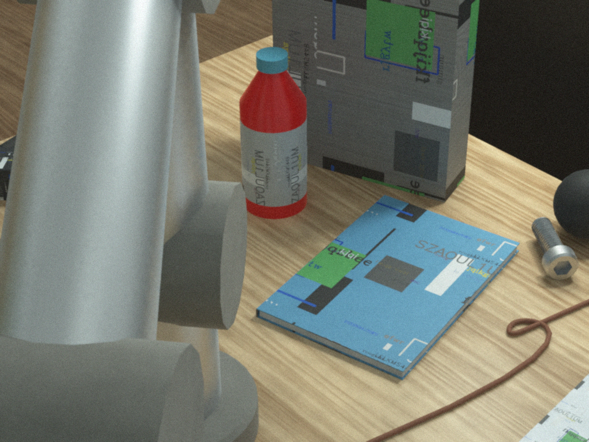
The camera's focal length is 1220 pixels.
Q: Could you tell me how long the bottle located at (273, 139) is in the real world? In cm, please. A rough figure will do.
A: approximately 17 cm
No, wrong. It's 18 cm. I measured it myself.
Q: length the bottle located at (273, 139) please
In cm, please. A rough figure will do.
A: 18 cm
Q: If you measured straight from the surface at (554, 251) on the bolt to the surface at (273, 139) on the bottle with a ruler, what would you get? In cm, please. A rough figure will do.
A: approximately 29 cm
